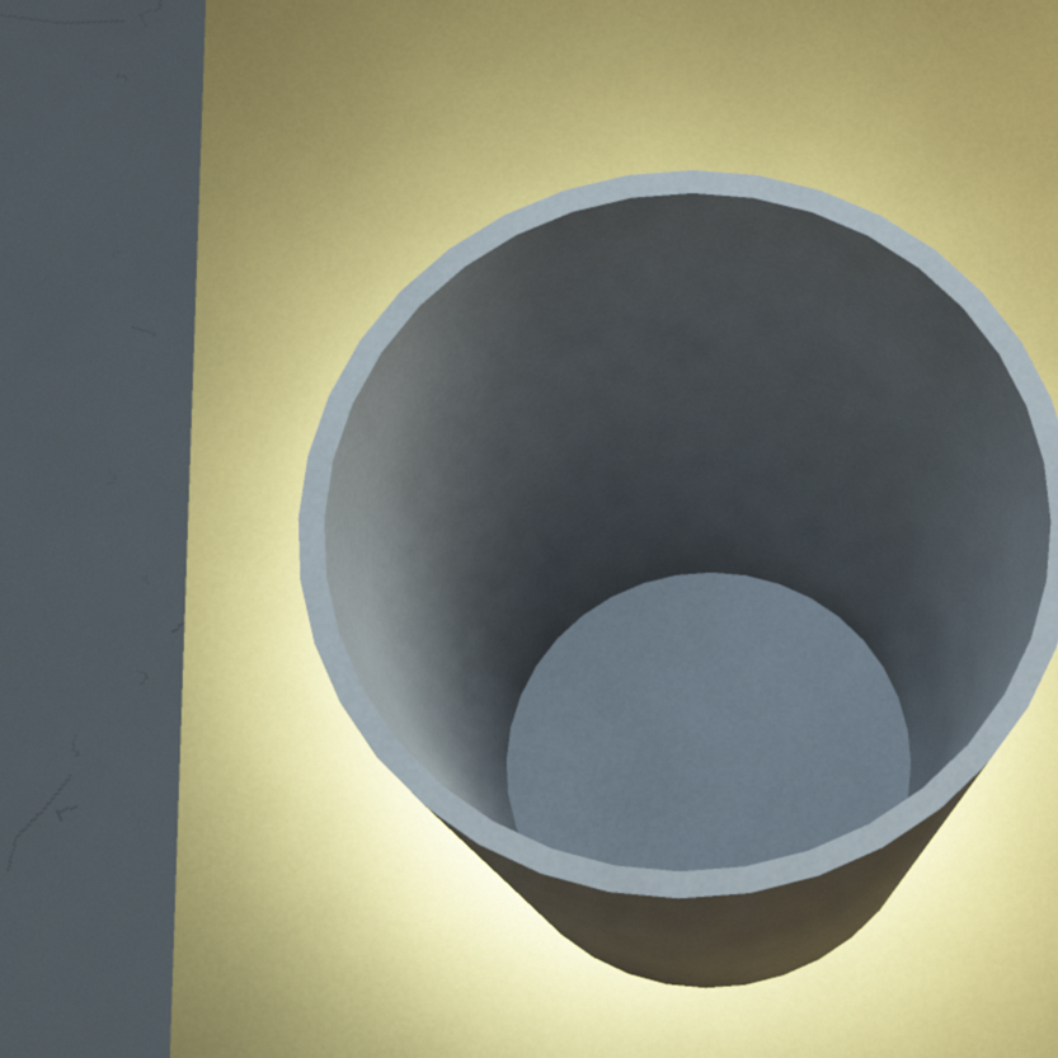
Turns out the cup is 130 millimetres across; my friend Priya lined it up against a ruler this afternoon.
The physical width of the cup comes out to 130 millimetres.
